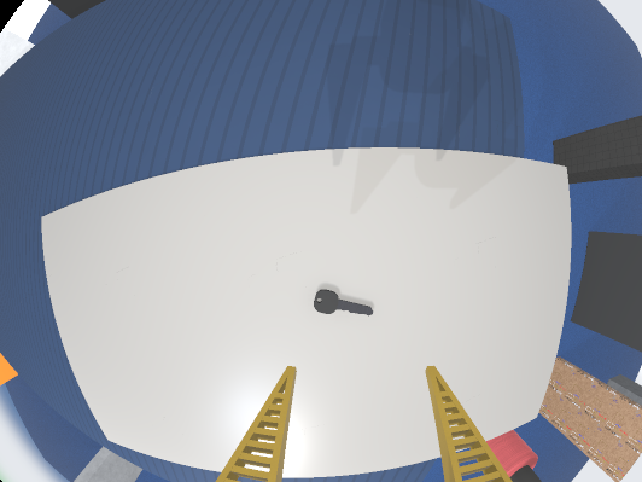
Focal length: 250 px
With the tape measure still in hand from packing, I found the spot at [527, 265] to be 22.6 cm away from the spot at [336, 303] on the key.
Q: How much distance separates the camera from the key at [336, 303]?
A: ~22.2 cm
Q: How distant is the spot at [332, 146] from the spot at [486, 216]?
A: ~17 cm
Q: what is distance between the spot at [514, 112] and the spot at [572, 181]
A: ~152.5 cm
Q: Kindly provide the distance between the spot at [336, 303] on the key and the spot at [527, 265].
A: 22.6 cm
